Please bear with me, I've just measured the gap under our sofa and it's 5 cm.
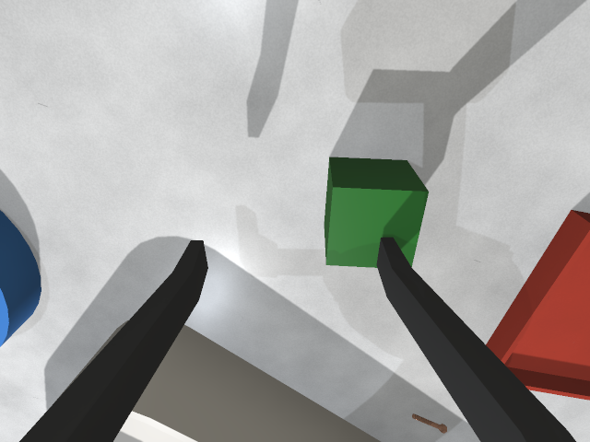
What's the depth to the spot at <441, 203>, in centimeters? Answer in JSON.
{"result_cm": 16.2}
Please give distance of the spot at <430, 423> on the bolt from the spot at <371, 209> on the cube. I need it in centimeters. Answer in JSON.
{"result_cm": 18.2}
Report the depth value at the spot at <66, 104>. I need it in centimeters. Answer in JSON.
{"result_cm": 14.9}
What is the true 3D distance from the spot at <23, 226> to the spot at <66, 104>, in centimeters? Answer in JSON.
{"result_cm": 7.2}
